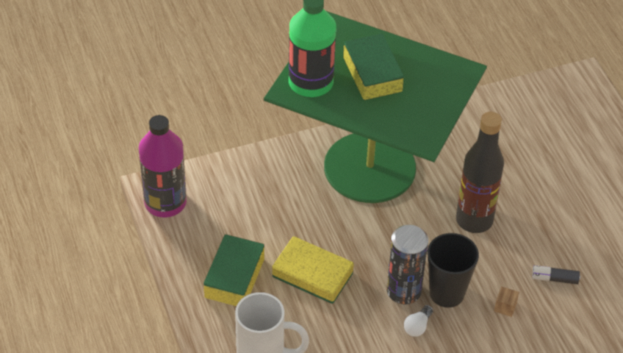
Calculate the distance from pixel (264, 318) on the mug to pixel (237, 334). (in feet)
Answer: roughly 0.2 ft
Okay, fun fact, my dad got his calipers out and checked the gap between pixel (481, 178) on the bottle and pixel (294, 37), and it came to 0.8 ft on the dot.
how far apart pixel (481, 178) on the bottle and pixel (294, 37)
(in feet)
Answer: 0.8 ft
